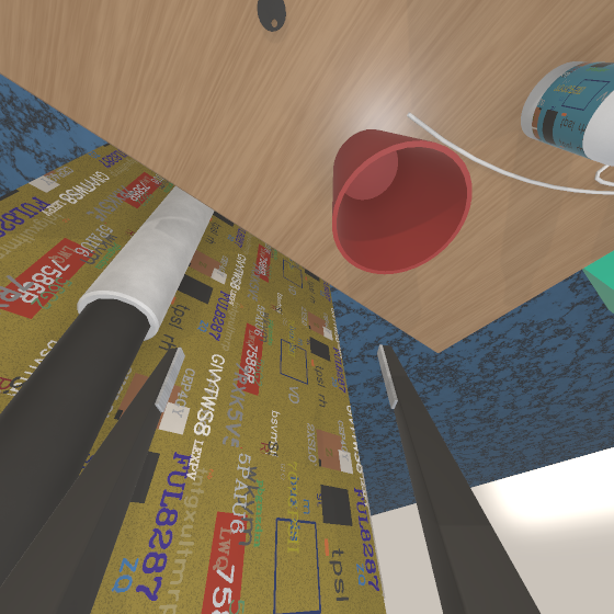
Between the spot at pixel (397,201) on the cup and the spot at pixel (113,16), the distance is 23.8 cm.
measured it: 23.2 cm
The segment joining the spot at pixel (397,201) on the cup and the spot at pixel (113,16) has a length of 23.2 cm.
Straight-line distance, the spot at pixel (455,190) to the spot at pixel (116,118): 25.4 cm.
